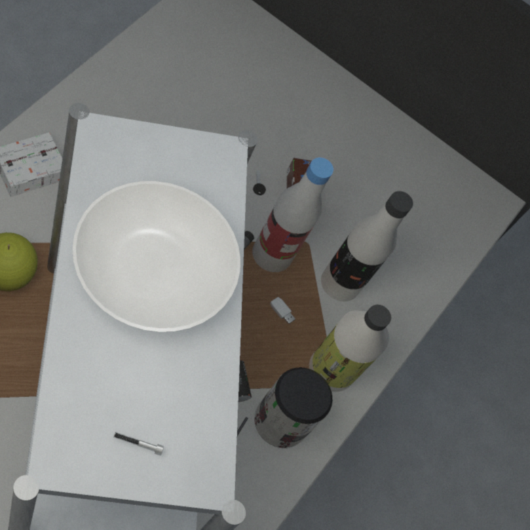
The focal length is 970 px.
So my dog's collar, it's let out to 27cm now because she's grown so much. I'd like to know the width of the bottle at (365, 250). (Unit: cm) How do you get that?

Distance from the camera ≈ 127.7 cm
Opposite edges: (352, 231), (385, 258)
Span in pixels = √((385 − 352)² + (258 − 231)²) = 43 px
Real span = distance from the camera × span in pixels ÷ focal length = 127.7 × 43 ÷ 970 = 5.7 cm
